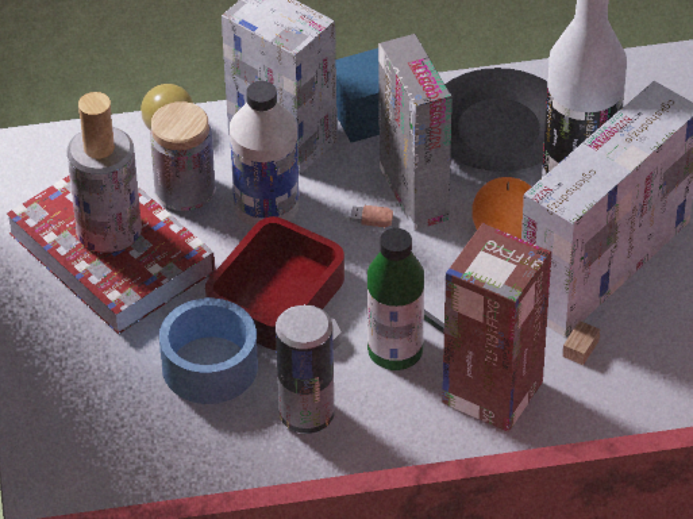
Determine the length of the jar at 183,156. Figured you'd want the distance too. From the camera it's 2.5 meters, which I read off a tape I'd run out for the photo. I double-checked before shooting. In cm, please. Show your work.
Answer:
Depth = 250.0 cm (from the question)
Endpoints: (177, 103), (187, 209)
Apparent size = sqrt((187 - 177)^2 + (209 - 103)^2) = 106 px
Focal length: about 2710 px
Real size = depth * apparent size / focal length = 250.0 * 106 / 2710 = 9.8 cm
